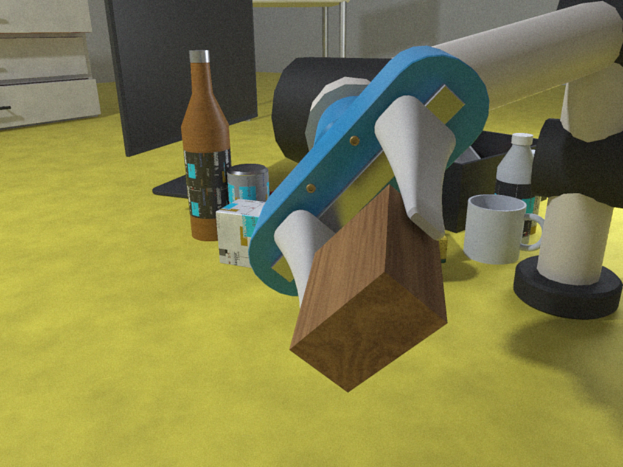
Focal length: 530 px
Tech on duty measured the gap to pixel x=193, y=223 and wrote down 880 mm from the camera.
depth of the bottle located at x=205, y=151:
825 mm
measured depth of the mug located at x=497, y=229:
761 mm
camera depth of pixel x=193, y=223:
880 mm
